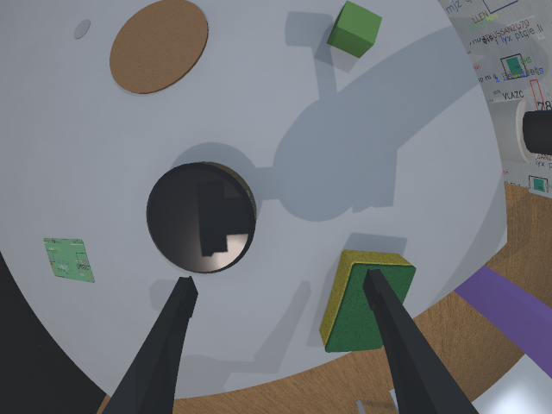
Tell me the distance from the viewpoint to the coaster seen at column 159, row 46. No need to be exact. 15 centimeters
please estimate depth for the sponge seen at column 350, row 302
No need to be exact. 18 centimeters
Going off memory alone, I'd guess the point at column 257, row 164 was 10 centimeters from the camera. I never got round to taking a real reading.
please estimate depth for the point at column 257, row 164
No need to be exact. 18 centimeters
